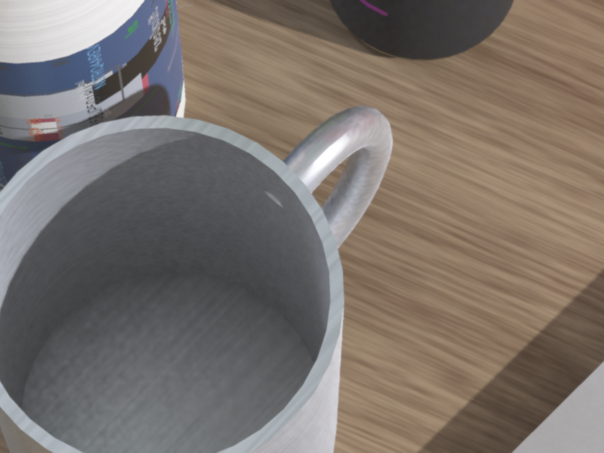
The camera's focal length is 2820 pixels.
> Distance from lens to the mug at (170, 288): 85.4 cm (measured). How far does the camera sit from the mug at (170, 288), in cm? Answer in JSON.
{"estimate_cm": 85.4}
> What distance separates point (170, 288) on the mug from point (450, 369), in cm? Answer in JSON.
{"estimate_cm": 8.8}
